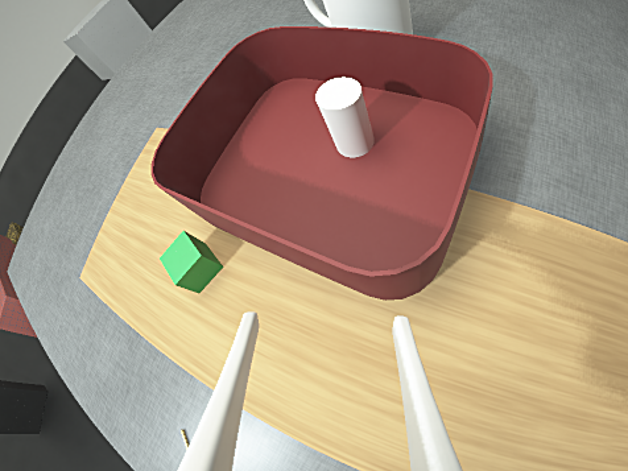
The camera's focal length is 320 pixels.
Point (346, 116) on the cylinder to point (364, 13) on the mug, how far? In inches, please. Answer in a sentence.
In the real scene, point (346, 116) on the cylinder and point (364, 13) on the mug are separated by 4 inches, point to point.
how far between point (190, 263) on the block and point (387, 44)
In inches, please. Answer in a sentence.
The straight-line distance between point (190, 263) on the block and point (387, 44) is 8.4 inches.
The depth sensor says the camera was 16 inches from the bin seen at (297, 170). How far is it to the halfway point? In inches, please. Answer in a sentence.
It works out to 8 inches.
